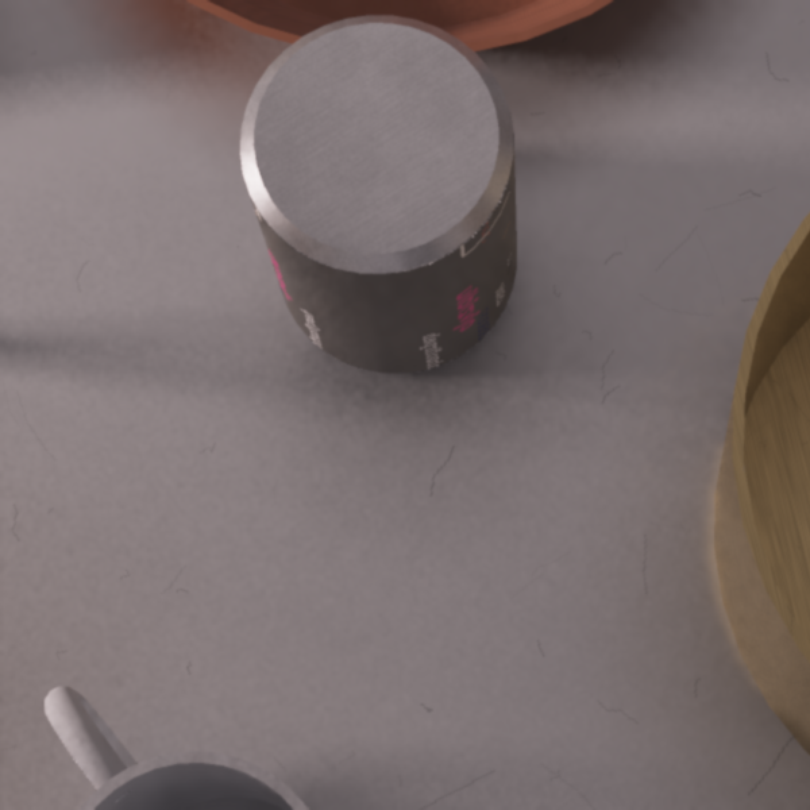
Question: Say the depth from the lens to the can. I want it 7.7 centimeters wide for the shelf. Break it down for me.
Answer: Actual span ~ 7.1 cm
Edges: (264, 234), (513, 152)
Apparent span = sqrt((513 - 264)**2 + (234 - 152)**2) = 262 px
Focal length ~ 2550 px
Distance = focal length * actual span / apparent span = 2550 * 7.1 / 262 = 69.1 cm
